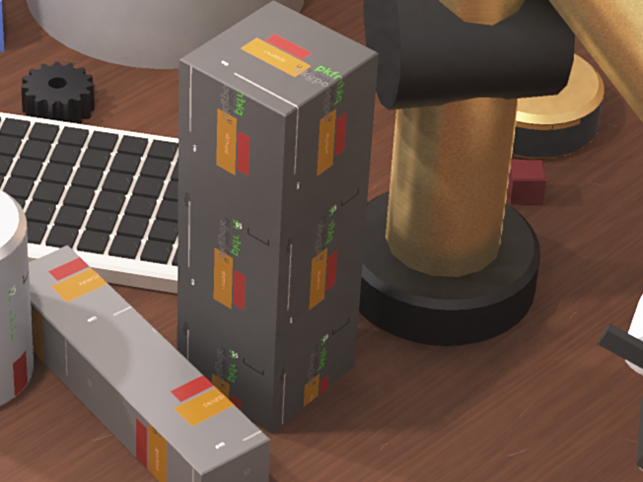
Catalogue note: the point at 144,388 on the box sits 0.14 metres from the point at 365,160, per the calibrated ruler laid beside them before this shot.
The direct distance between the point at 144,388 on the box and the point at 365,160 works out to 0.14 metres.
